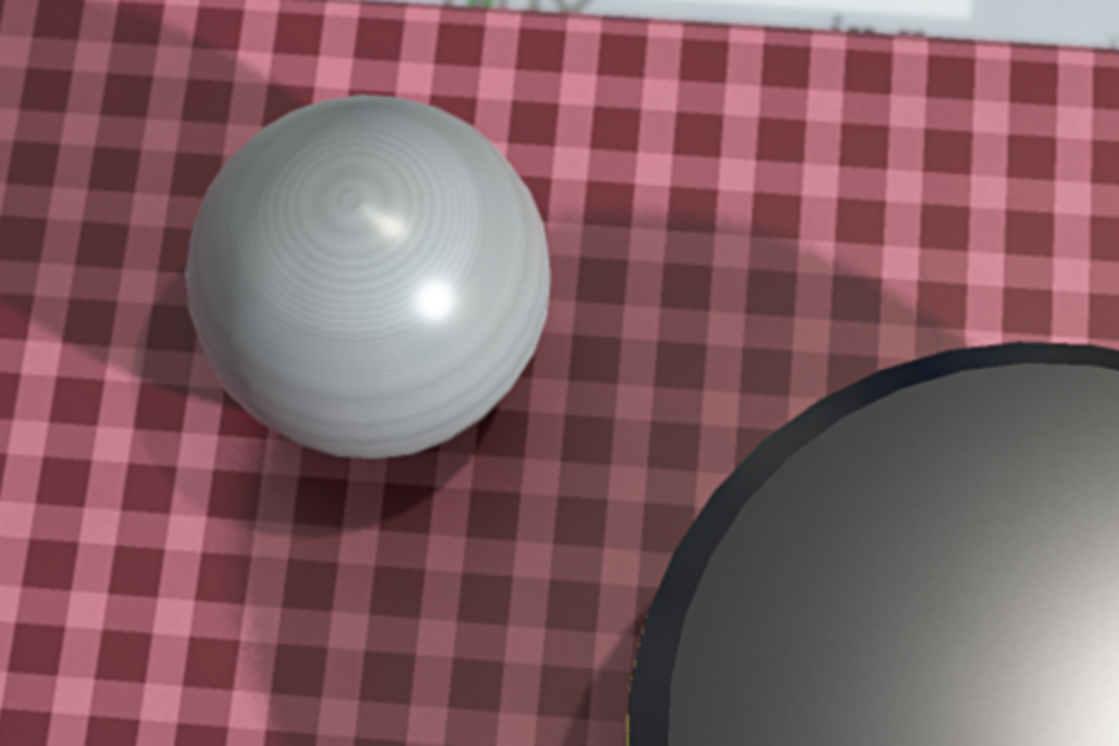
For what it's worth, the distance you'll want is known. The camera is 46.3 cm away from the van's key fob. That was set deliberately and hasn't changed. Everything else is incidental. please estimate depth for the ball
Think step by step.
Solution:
True span ≈ 3.9 cm
Opposite edges: (239, 148), (495, 403)
Apparent span = √((495 − 239)² + (403 − 148)²) = 361 px
Focal length ≈ 2870 px
Depth = focal length × true span / apparent span = 2870 × 3.9 / 361 = 31.0 cm
